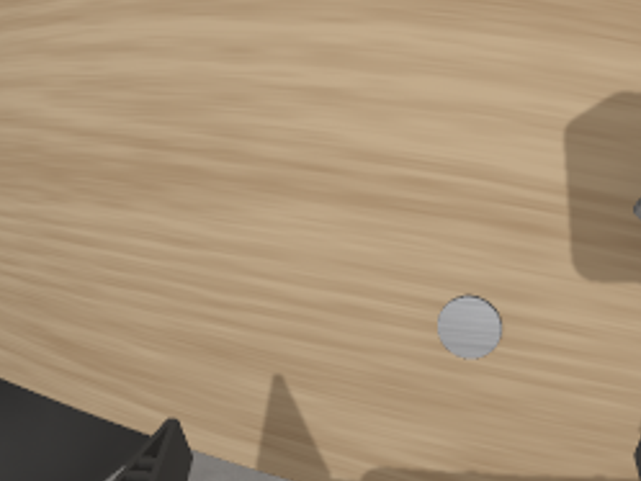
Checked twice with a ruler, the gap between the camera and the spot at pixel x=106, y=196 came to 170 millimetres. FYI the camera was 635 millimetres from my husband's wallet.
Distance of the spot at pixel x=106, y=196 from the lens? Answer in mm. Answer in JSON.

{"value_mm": 170}

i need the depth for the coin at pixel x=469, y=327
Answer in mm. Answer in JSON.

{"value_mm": 134}

